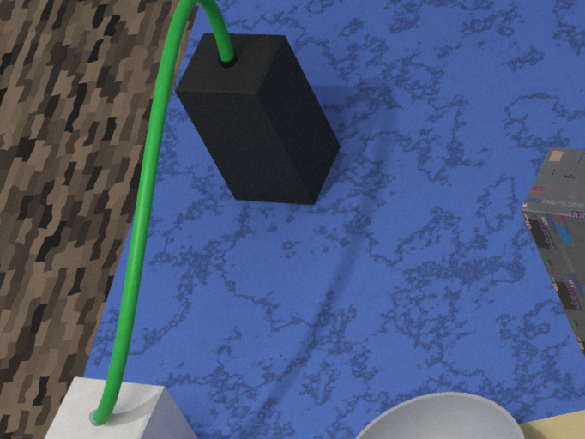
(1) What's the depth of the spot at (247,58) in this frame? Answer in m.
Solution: about 2.02m
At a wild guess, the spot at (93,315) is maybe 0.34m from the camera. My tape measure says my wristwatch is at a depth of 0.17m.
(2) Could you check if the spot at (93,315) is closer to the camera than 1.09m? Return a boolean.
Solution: false
